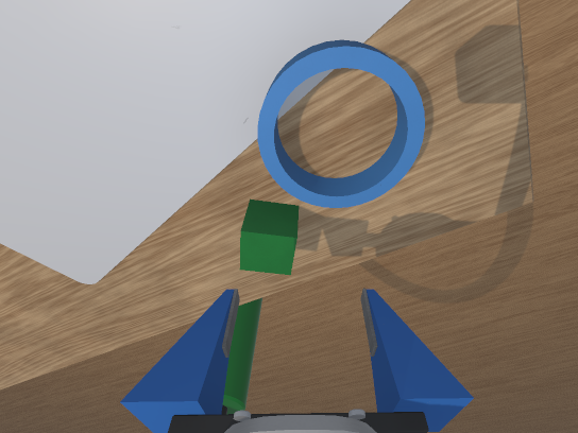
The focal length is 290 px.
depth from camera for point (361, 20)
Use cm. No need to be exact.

~15 cm

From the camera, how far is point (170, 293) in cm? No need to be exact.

~30 cm

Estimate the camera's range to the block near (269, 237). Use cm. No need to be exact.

~20 cm

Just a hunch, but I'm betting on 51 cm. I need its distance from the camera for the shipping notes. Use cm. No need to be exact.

~20 cm

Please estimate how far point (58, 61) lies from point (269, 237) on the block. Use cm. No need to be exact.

~16 cm

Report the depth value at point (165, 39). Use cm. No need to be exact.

~16 cm

